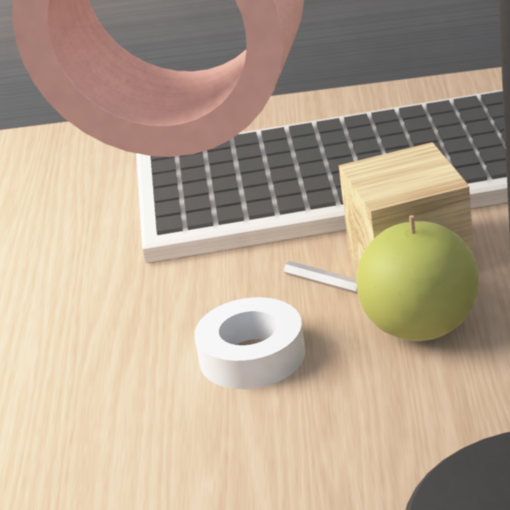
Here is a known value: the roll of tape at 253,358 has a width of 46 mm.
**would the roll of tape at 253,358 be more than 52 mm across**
no

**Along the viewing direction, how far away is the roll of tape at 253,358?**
616 mm

